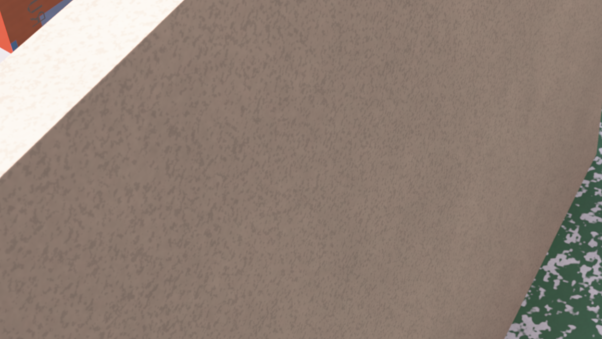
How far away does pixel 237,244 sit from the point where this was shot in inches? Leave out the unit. 5.7
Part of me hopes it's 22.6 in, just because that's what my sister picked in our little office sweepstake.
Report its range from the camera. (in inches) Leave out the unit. 5.7
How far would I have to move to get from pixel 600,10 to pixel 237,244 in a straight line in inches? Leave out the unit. 8.6
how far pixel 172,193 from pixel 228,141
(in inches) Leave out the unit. 0.5
